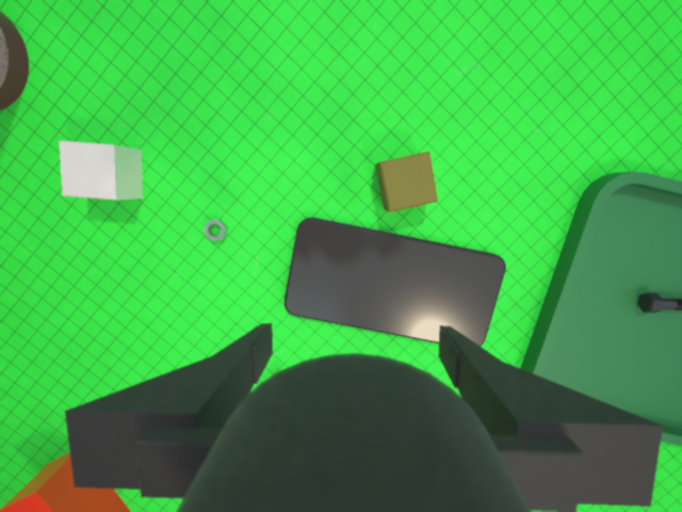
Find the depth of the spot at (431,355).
10.6 inches
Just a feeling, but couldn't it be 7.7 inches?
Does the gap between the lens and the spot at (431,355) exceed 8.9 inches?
yes
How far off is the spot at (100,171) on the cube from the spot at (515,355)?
11.6 inches
